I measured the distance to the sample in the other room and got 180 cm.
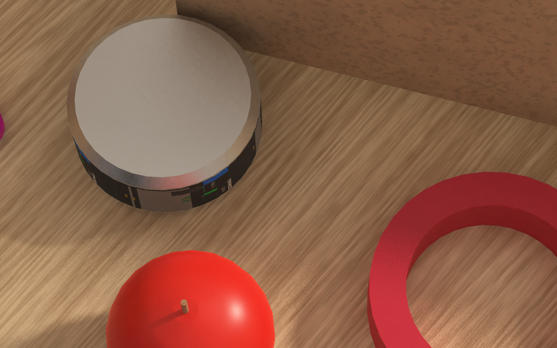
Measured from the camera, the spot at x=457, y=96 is 72.4 cm away.
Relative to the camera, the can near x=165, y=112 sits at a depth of 69.1 cm.
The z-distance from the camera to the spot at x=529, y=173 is 71.5 cm.
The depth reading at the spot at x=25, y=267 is 70.1 cm.
